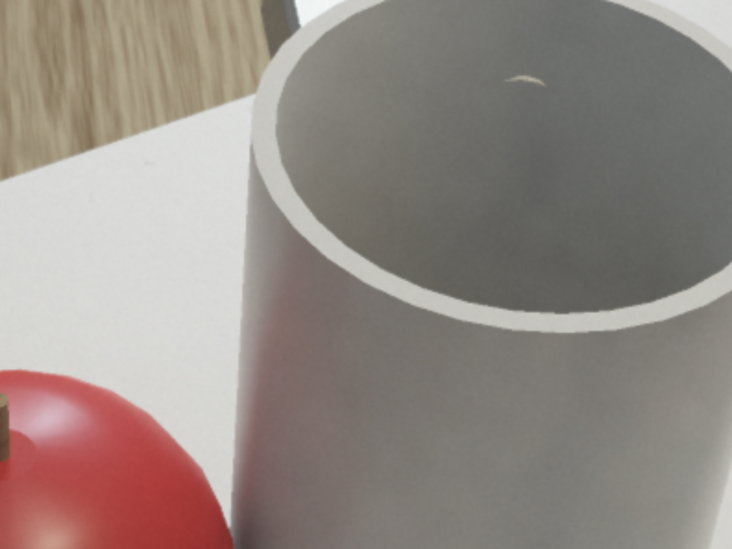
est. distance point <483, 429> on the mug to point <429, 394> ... 0.8 centimeters
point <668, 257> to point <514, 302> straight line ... 3.1 centimeters
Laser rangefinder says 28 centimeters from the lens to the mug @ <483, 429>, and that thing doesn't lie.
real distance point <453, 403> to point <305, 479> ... 3.1 centimeters
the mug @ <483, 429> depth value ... 28 centimeters
